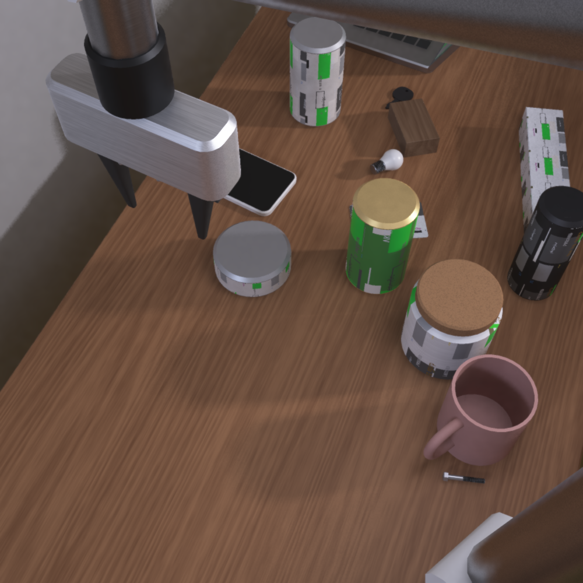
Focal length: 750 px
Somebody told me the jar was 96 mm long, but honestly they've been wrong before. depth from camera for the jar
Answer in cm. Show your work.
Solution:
Physical size ≈ 12.2 cm
Edges: (428, 375), (473, 262)
Size in pixels = √((473 - 428)² + (375 - 262)²) = 122 px
Distance = focal length × physical size / size in pixels = 750 × 12.2 / 122 = 75.0 cm
